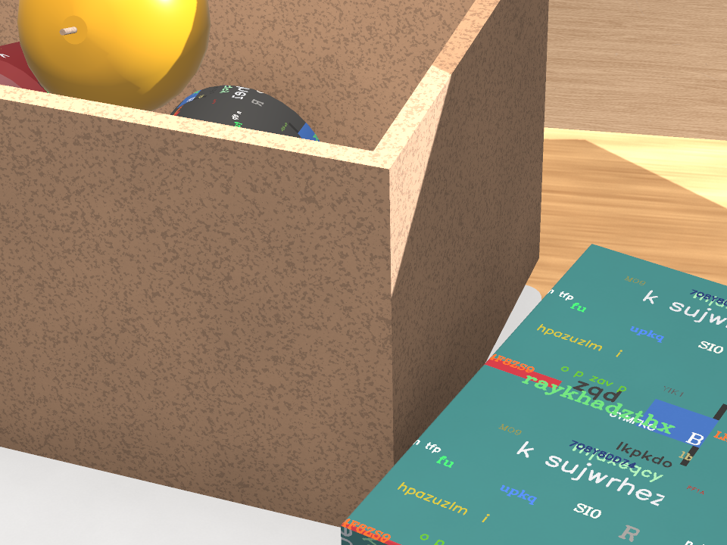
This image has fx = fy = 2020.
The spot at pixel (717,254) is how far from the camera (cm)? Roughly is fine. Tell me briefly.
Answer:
Relative to the camera, the spot at pixel (717,254) sits at a depth of 93cm.
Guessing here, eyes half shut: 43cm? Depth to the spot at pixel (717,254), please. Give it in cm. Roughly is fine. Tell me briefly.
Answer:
The z-distance from the camera to the spot at pixel (717,254) is 93cm.
